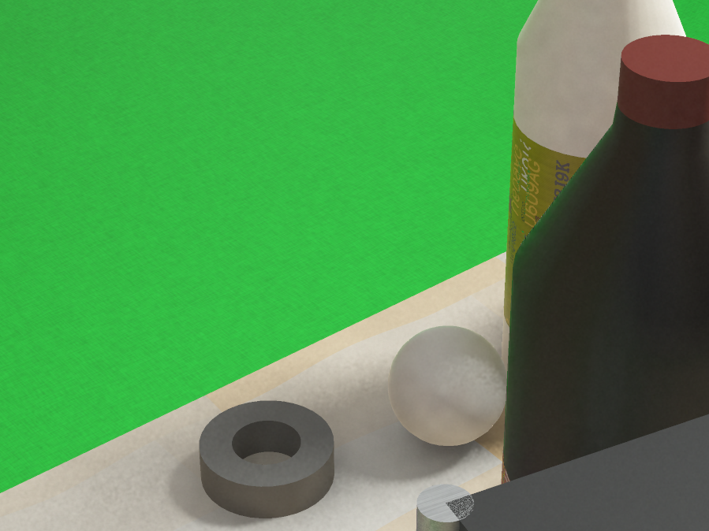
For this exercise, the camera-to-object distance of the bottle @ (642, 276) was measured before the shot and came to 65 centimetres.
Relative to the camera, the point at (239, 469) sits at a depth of 97 centimetres.
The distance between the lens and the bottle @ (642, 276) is 65 centimetres.
